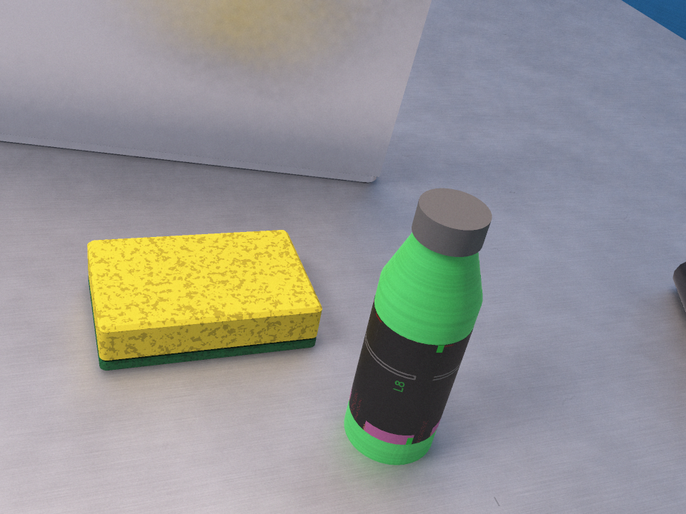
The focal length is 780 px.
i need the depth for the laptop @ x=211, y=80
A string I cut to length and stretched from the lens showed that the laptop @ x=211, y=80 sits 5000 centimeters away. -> 5000 centimeters can't be right. It looks like about 50.2 centimeters.
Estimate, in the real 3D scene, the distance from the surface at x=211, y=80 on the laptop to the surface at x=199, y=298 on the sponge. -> 17 centimeters
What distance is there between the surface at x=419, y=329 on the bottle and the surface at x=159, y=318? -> 13.7 centimeters
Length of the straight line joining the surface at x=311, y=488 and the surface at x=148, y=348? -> 10.7 centimeters
